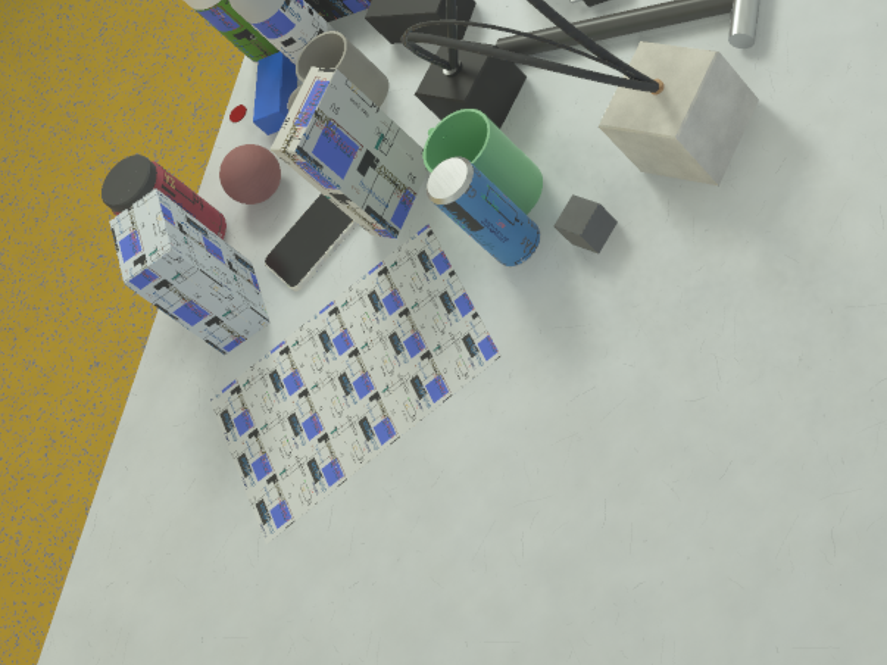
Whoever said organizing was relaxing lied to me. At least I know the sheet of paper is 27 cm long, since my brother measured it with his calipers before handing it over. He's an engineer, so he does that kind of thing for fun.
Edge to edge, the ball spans 6 cm.
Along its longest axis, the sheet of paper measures 27 cm.
